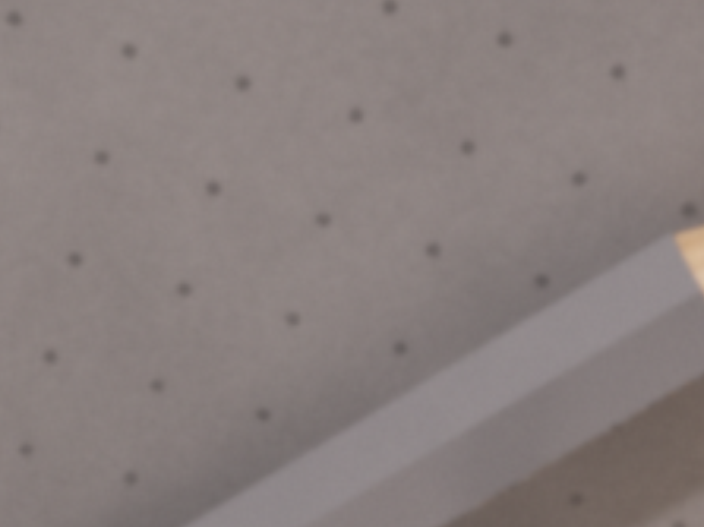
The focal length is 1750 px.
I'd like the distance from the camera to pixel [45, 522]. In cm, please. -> 13 cm
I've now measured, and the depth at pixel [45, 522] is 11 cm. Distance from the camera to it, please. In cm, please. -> 11 cm
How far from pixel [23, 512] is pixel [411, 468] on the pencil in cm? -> 3 cm
